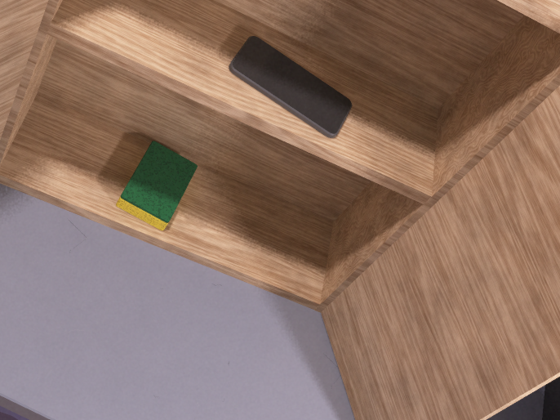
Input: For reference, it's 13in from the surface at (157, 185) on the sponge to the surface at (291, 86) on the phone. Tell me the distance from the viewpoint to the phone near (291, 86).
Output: 47.7in
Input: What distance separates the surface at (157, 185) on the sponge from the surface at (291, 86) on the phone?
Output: 13in
